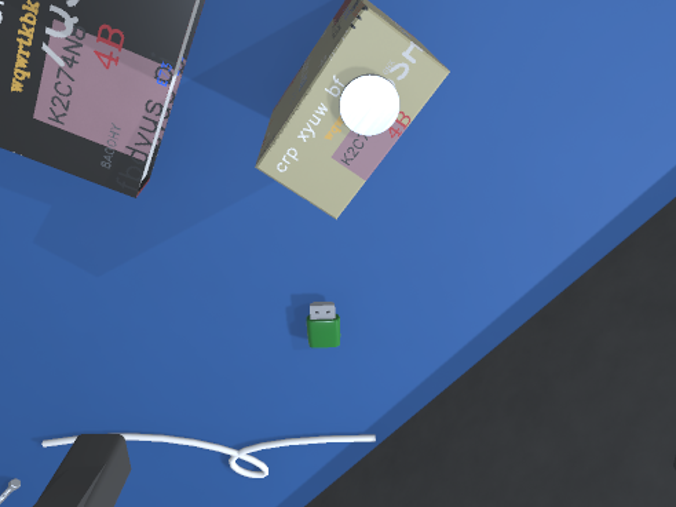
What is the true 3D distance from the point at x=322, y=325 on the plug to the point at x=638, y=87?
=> 0.199 m
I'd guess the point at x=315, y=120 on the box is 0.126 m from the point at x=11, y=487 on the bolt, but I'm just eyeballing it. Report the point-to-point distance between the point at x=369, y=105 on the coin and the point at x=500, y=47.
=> 0.111 m
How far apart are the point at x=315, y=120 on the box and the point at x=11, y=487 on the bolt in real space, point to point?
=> 0.342 m
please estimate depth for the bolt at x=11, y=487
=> 0.388 m
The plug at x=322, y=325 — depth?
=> 0.333 m
